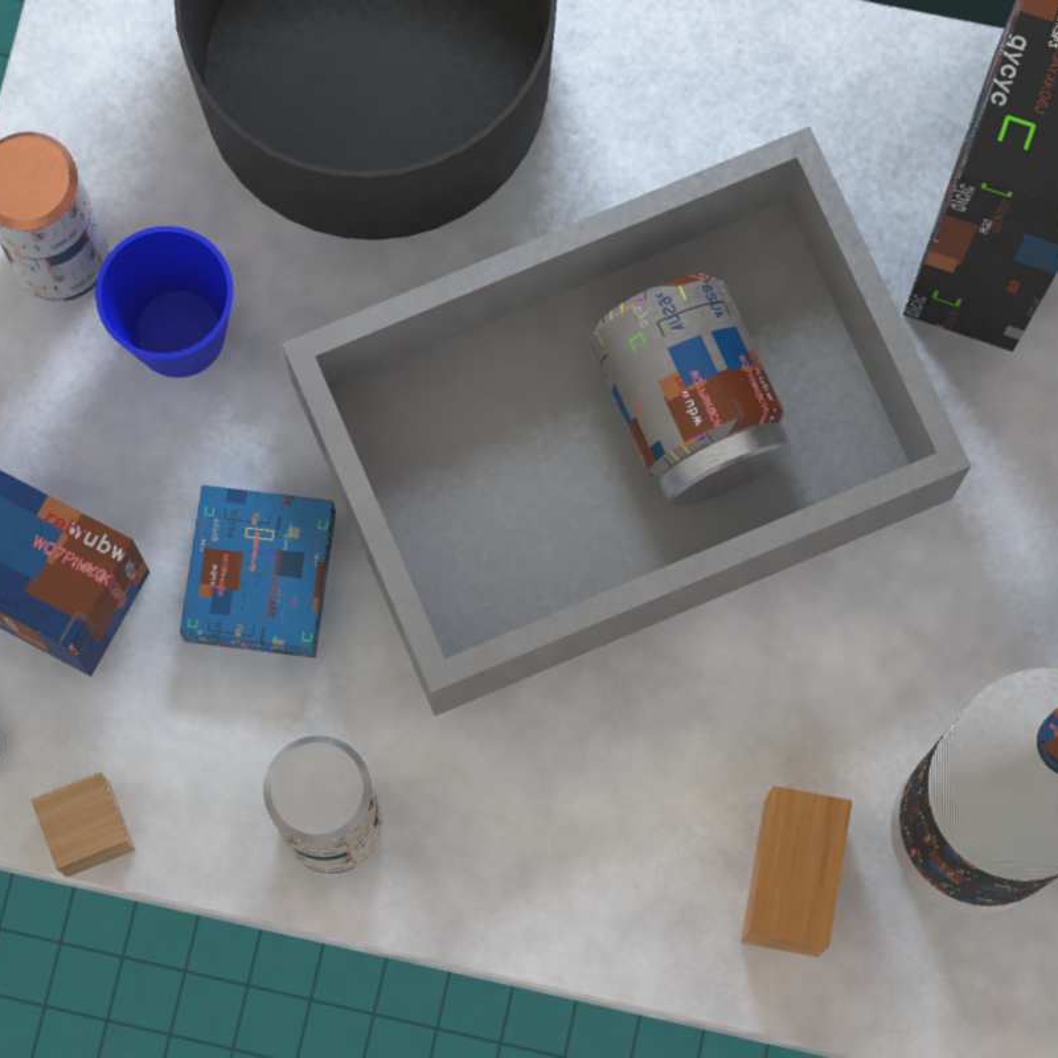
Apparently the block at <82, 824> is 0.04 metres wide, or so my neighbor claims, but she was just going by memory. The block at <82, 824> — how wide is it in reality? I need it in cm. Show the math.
Depth ≈ 165.1 cm
Opposite edges: (45, 839), (119, 811)
Size in the image = √((119 − 45)² + (839 − 811)²) = 79 px
Focal length ≈ 3200 px
Real size = depth × size in the image / focal length = 165.1 × 79 / 3200 = 4.1 cm
